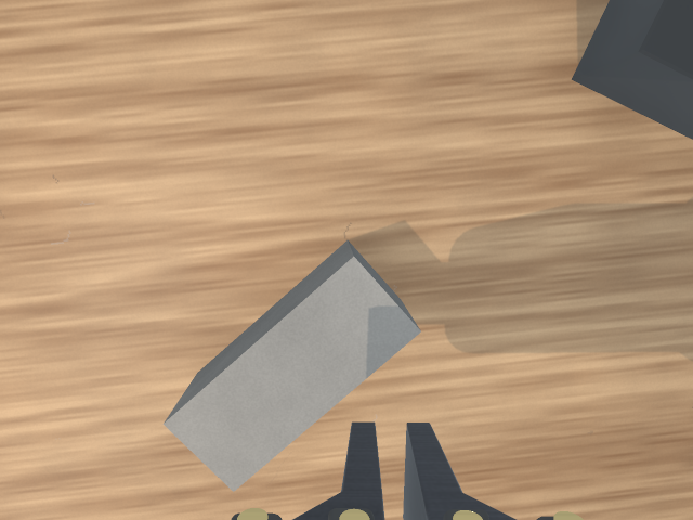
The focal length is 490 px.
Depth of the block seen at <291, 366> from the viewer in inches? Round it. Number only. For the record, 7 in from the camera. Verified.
7
